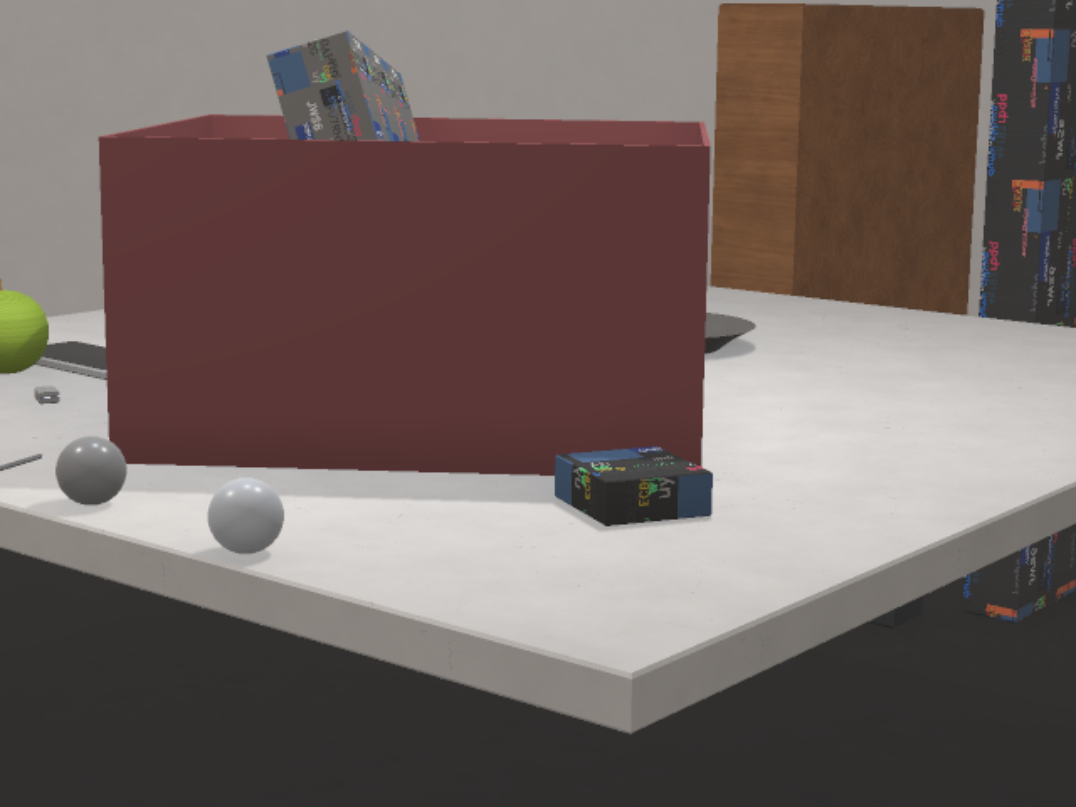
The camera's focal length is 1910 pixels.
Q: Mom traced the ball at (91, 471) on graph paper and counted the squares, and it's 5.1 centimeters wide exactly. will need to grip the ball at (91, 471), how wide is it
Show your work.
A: Actual size = 5.1 cm, as given
Answer: 5.1 cm
